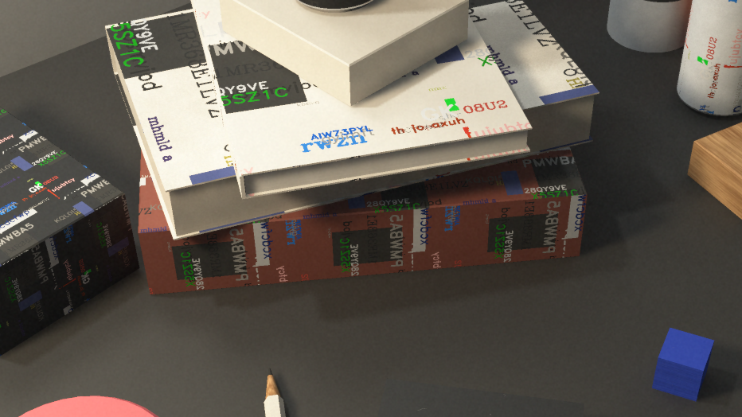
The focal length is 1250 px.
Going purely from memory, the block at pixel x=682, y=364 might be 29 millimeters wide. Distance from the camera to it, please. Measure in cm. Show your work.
Physical size ~ 2.4 cm
Edges: (658, 356), (706, 371)
Apparent size = sqrt((706 - 658)**2 + (371 - 356)**2) = 50 px
Distance from the camera = focal length * physical size / apparent size = 1250 * 2.4 / 50 = 60.0 cm
